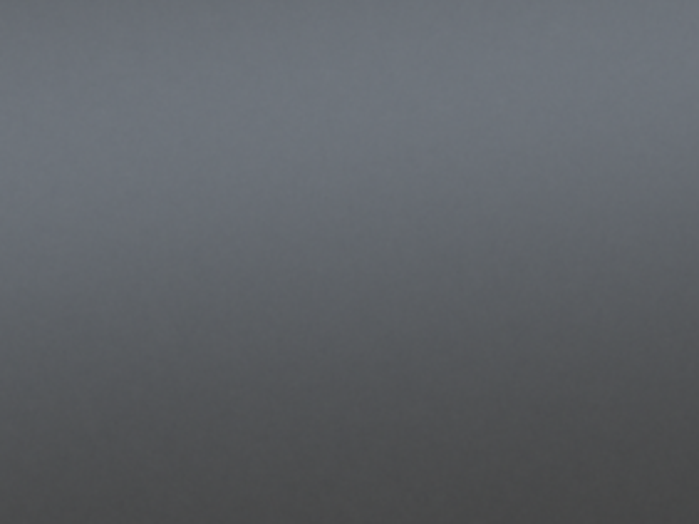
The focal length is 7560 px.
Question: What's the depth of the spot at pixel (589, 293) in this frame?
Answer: about 15 in

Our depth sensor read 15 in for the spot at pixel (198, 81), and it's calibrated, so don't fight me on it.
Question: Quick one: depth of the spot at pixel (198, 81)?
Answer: 15 in

